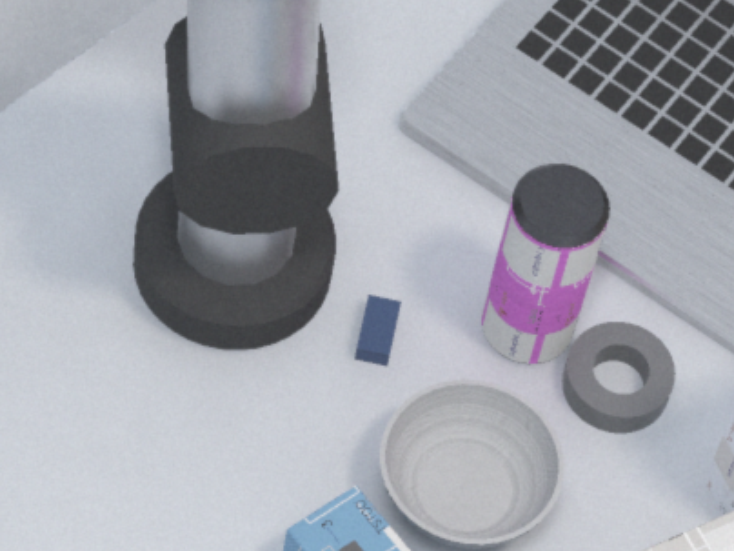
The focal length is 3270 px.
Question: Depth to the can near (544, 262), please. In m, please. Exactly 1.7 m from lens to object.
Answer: 1.7 m

